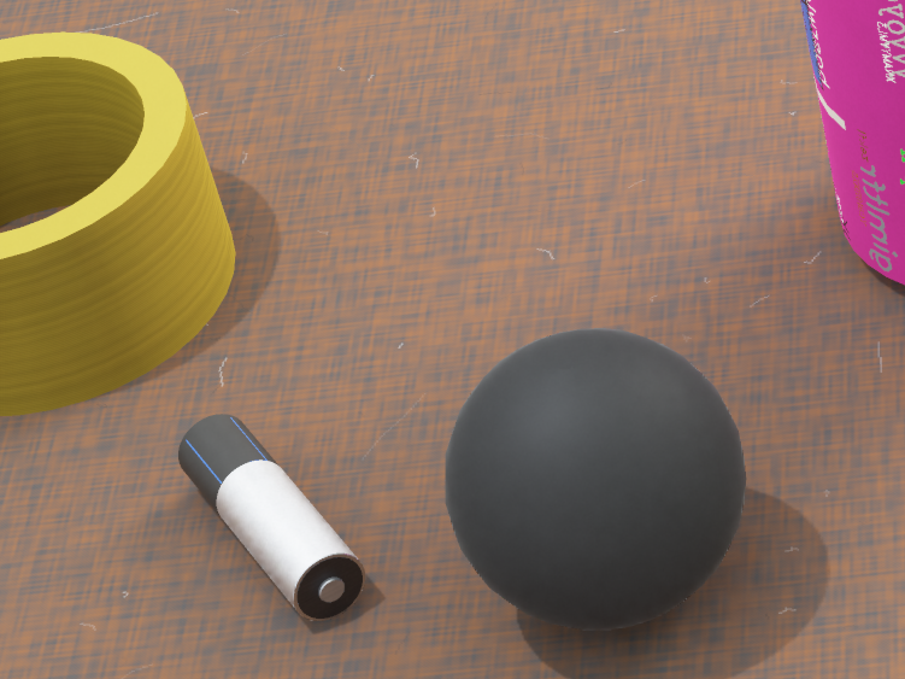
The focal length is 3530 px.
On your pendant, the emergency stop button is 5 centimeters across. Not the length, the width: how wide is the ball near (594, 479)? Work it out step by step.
Distance ≈ 76.8 cm
Edges: (445, 479), (745, 479)
Size in the image = 745 - 445 = 300 px
True size = distance × size in the image / focal length = 76.8 × 300 / 3530 = 6.5 cm
